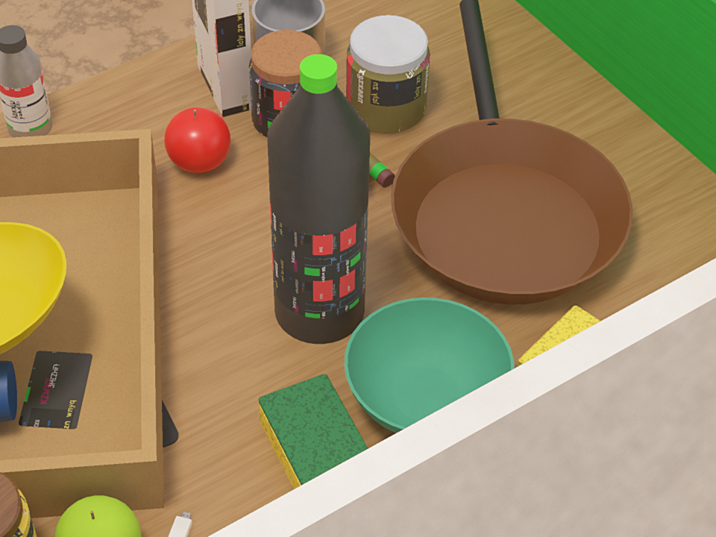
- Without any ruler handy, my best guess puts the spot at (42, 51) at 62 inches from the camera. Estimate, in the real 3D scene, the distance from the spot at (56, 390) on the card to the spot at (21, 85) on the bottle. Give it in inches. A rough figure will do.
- 14 inches
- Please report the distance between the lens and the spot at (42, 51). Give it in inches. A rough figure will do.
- 107 inches
